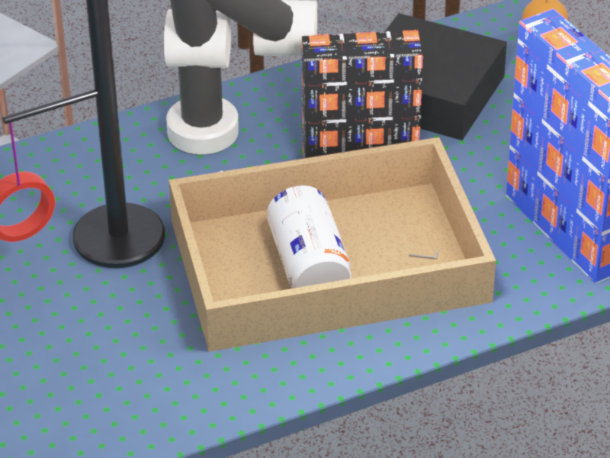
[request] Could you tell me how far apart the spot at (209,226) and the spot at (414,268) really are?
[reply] About 33 cm.
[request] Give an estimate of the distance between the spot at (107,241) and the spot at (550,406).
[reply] About 111 cm.
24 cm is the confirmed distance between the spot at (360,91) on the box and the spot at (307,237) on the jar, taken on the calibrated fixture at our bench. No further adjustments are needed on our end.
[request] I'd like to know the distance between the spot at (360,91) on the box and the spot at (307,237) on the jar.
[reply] 24 cm.
